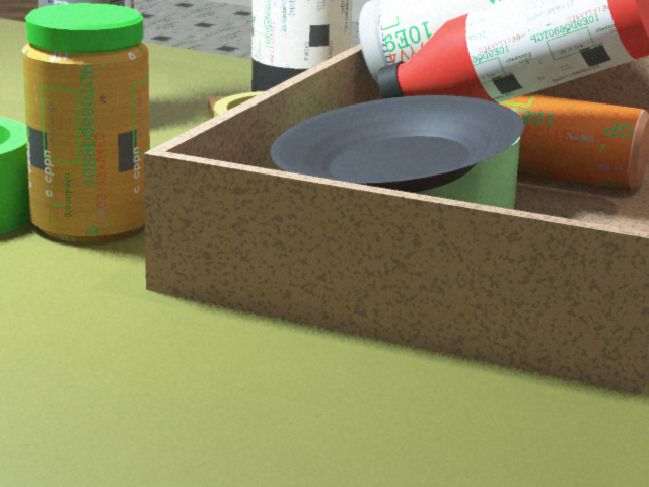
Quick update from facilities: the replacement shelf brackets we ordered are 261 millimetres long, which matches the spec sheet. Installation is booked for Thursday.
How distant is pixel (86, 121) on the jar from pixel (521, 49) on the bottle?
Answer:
roughly 255 millimetres
